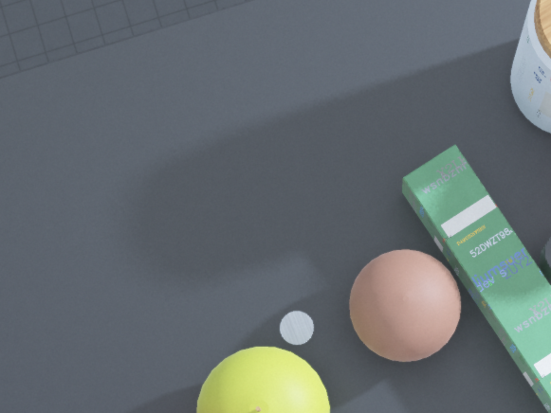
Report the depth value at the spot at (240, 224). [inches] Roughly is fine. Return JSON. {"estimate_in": 42}
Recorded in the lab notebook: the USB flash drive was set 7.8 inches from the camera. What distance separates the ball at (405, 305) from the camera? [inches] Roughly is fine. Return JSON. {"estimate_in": 39}
